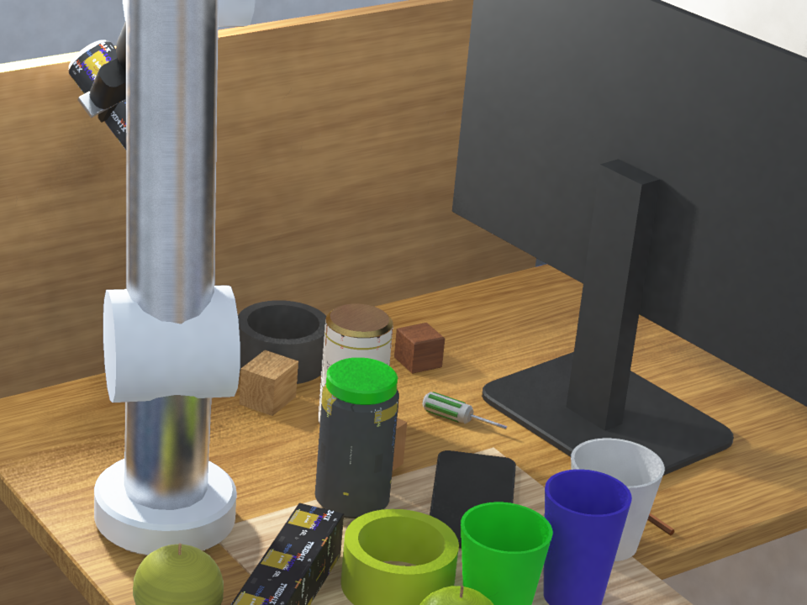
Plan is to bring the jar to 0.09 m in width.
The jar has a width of 0.07 m.
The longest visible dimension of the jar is 0.15 m.
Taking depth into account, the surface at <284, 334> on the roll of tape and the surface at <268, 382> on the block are 0.15 m apart.
